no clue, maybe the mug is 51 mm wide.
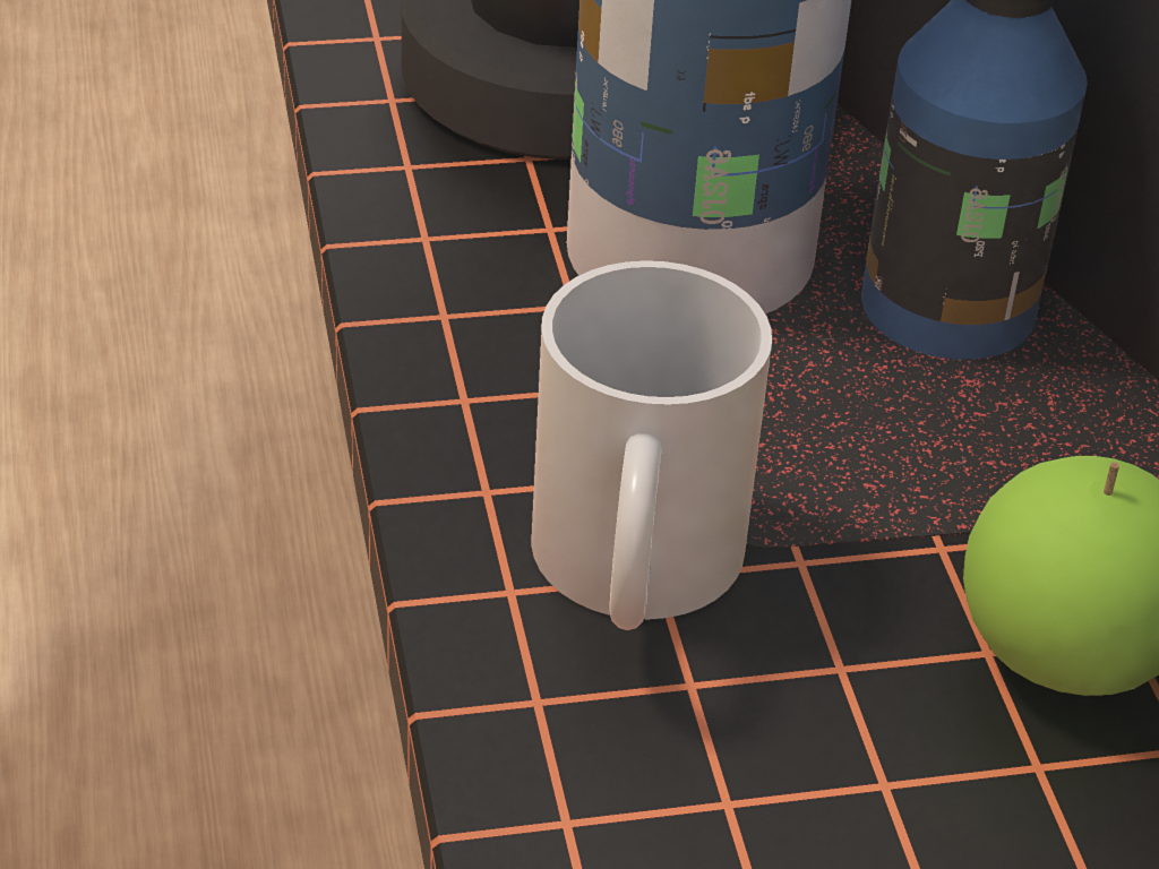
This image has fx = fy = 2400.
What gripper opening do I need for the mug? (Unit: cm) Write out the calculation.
Depth ≈ 68.8 cm
Opposite edges: (537, 440), (757, 451)
Apparent span = √((757 − 537)² + (451 − 440)²) = 220 px
Actual span = depth × apparent span / focal length = 68.8 × 220 / 2400 = 6.3 cm
